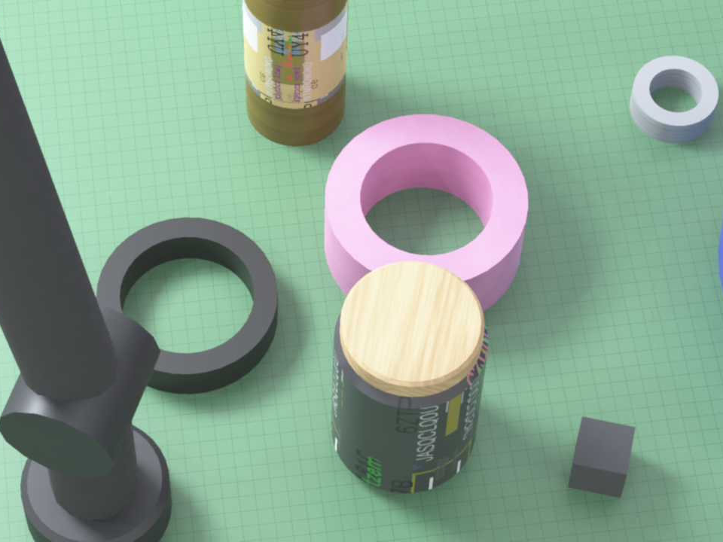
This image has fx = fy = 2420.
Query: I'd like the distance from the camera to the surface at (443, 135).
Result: 139.8cm.
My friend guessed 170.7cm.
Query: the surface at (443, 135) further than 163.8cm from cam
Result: No.
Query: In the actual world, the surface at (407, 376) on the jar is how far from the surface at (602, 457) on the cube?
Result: 14.6cm.
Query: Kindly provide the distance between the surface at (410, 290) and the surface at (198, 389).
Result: 16.7cm.
